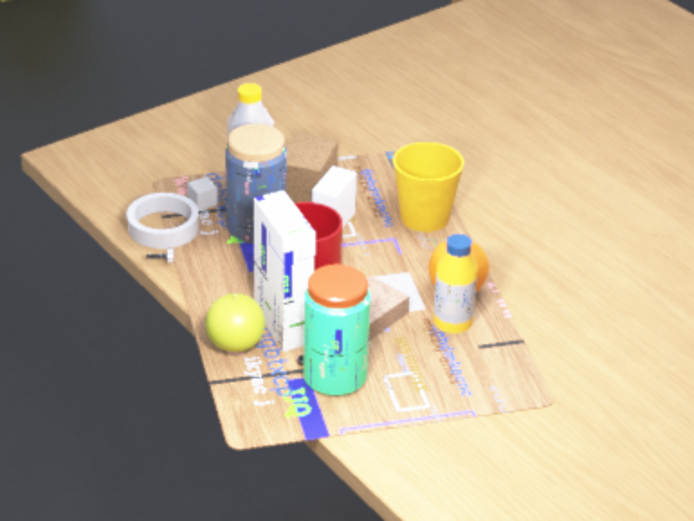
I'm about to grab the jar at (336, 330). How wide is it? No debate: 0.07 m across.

0.07 m

